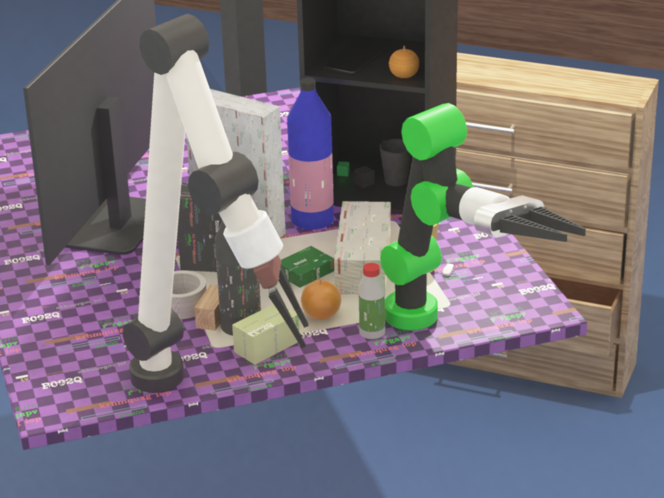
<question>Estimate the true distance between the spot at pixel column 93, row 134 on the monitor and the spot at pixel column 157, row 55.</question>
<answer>Roughly 2.6 ft</answer>
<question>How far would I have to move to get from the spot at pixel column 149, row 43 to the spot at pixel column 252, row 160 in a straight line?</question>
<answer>Roughly 2.5 ft</answer>
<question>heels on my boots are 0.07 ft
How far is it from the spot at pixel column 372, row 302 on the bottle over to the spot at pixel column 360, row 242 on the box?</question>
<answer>Roughly 0.7 ft</answer>
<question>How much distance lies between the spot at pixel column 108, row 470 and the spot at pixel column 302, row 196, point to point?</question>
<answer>Roughly 4 ft</answer>
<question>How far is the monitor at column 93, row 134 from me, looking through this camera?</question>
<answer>Roughly 10.8 ft</answer>
